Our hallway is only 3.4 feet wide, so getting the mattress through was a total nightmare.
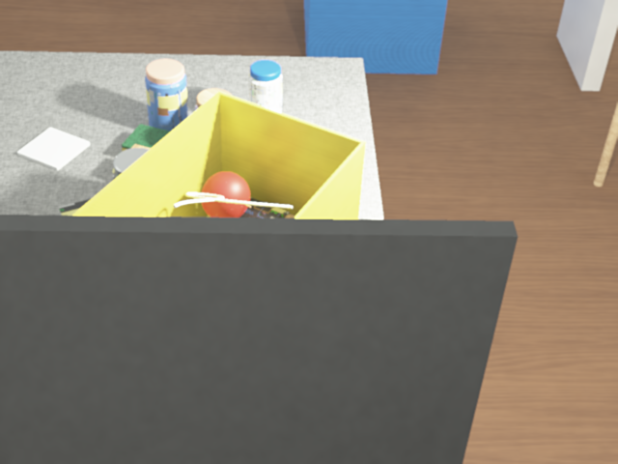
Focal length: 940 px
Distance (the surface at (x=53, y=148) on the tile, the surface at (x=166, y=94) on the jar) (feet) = 0.8
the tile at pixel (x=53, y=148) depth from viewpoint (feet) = 5.6
